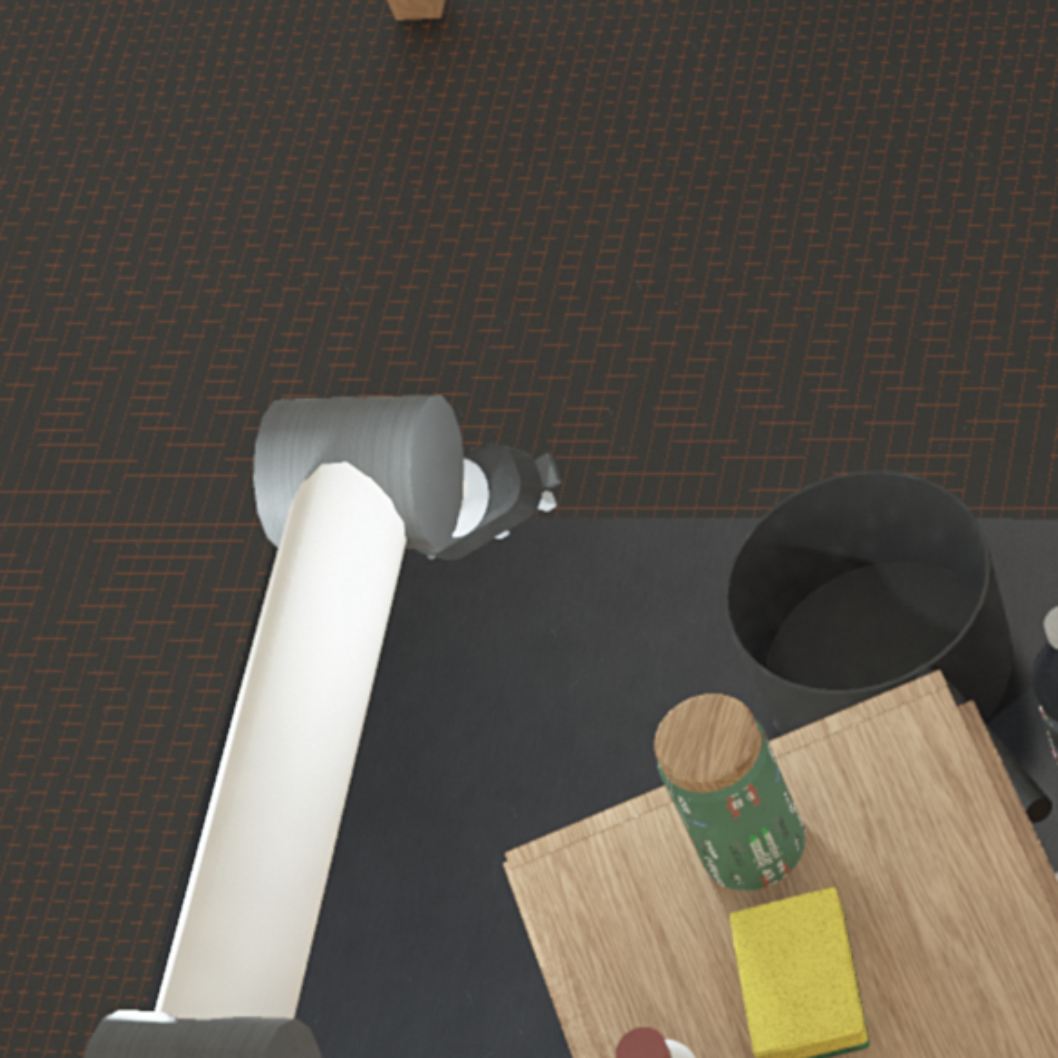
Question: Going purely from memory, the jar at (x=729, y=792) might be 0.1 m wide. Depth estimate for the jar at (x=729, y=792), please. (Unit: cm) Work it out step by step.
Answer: Actual span ~ 6.6 cm
Endpoints: (679, 814), (780, 770)
Span in the image = sqrt((780 - 679)**2 + (814 - 770)**2) = 110 px
Focal length ~ 3750 px
Depth = focal length * actual span / span in the image = 3750 * 6.6 / 110 = 225.0 cm
